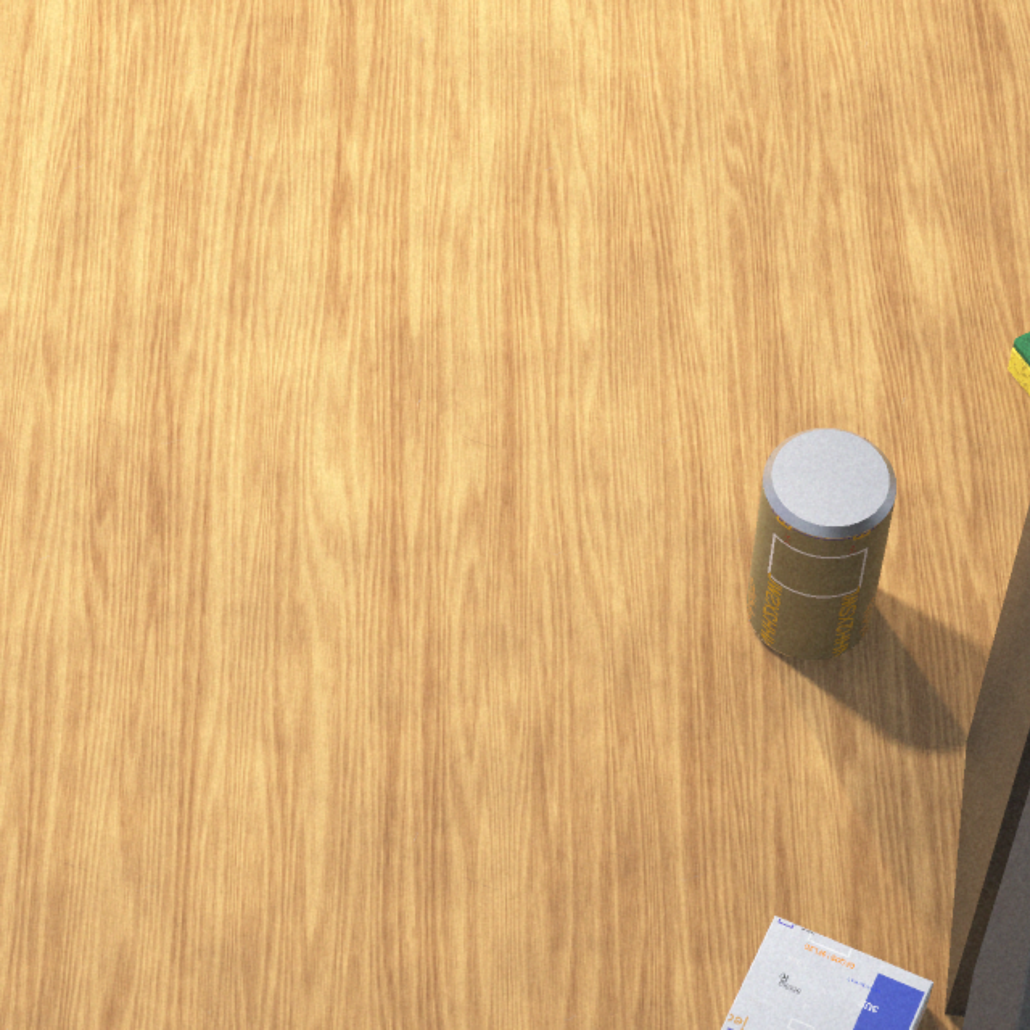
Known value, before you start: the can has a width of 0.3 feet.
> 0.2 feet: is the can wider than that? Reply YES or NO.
YES
